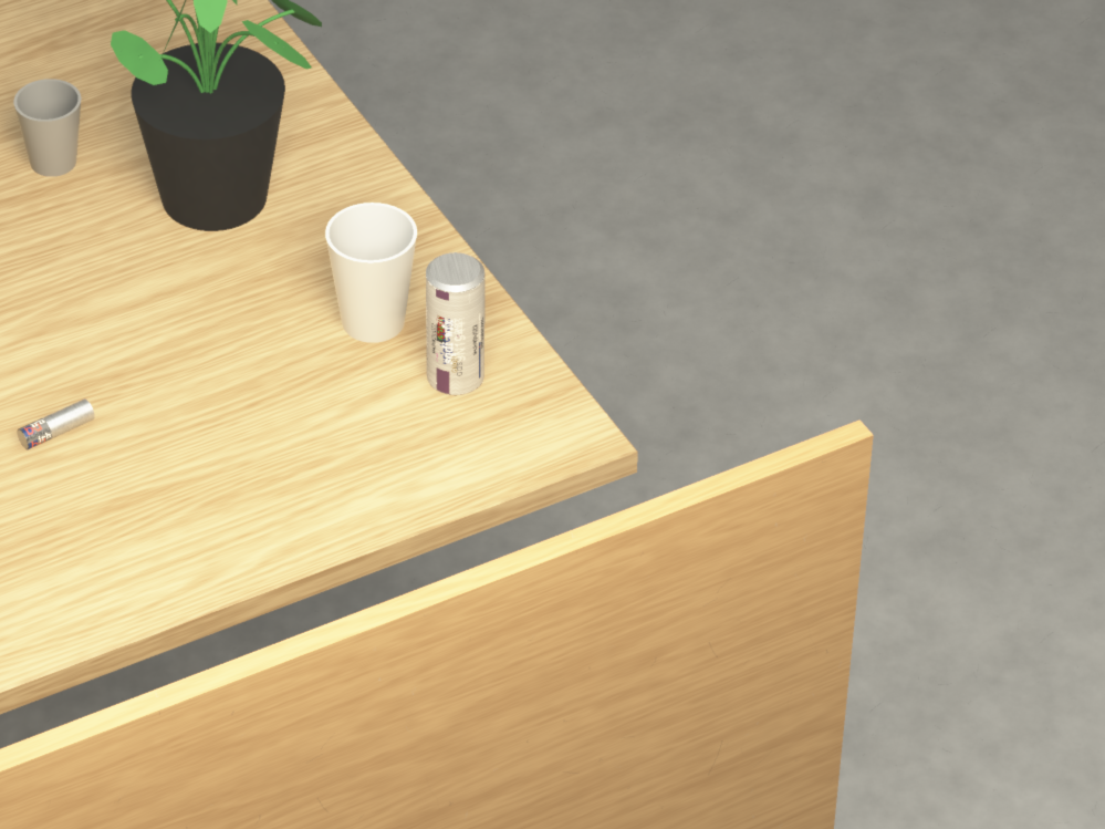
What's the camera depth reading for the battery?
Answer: It's about 3.5 metres away.
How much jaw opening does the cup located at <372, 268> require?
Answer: 0.07 metres or so.
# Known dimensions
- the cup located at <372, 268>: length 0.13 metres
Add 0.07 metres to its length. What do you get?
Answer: That would be 0.2 metres.
